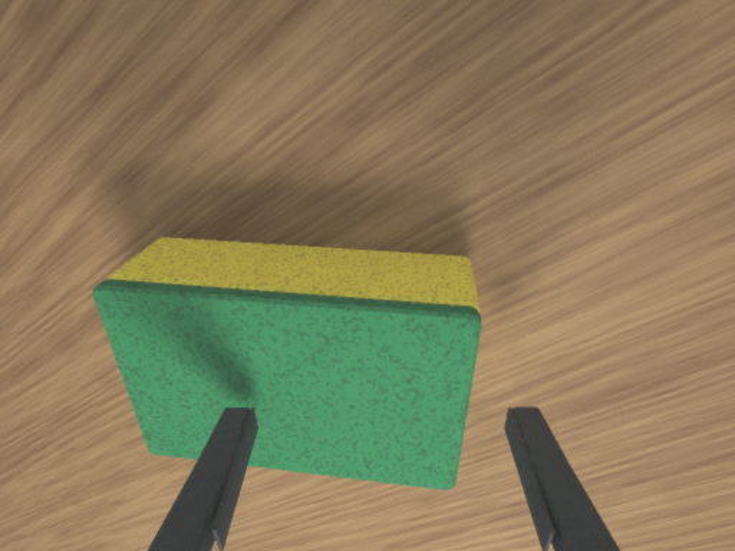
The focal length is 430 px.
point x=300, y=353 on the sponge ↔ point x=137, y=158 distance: 8.8cm.
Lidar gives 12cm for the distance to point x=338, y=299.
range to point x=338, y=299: 12cm.
